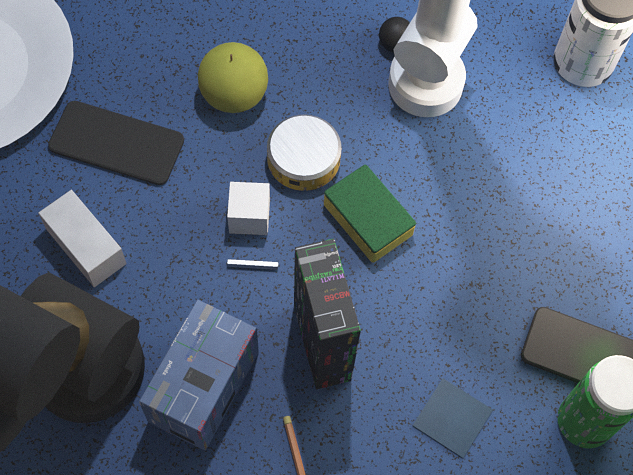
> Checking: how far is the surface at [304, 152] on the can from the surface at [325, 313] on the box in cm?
Around 27.4cm.
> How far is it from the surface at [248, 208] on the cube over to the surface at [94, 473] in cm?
Around 32.4cm.
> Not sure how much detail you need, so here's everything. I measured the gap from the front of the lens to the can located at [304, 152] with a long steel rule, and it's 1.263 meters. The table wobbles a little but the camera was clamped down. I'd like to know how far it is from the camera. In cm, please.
It's 126.3cm away.
